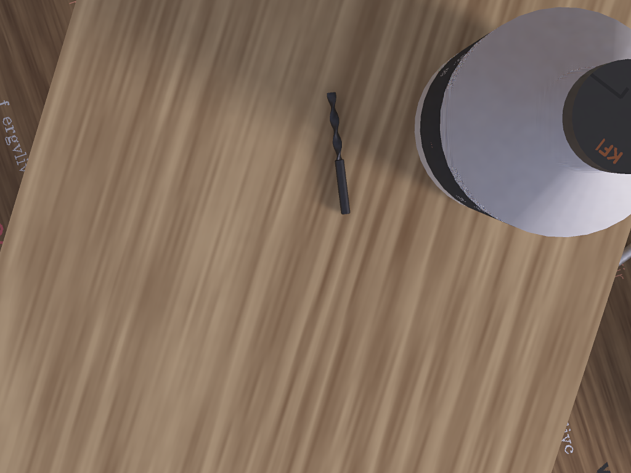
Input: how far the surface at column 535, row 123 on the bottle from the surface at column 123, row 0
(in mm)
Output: About 288 mm, straight-line.
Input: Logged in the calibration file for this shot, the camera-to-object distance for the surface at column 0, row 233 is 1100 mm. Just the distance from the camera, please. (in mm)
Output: The stated value is 1100 mm.
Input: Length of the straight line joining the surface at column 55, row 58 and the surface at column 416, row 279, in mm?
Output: 427 mm
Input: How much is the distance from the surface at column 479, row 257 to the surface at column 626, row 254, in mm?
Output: I get 362 mm.
